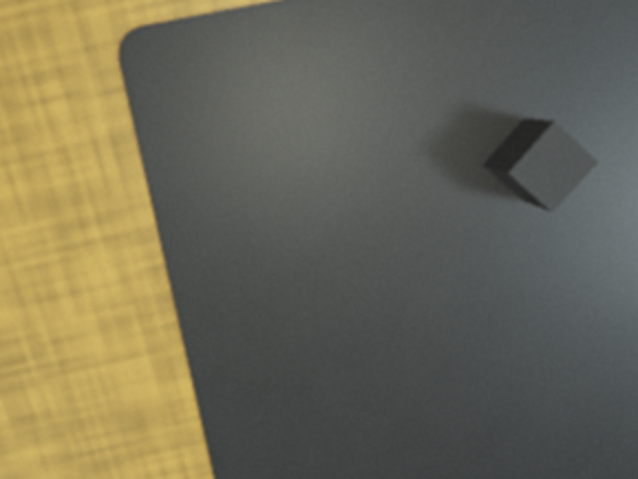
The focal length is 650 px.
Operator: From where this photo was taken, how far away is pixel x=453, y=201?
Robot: About 33.4 centimeters.
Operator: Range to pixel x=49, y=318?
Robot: About 31.3 centimeters.
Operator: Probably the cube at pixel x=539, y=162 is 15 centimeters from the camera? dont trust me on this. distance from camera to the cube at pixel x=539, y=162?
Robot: About 30.5 centimeters.
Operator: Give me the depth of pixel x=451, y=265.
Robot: About 34.1 centimeters.
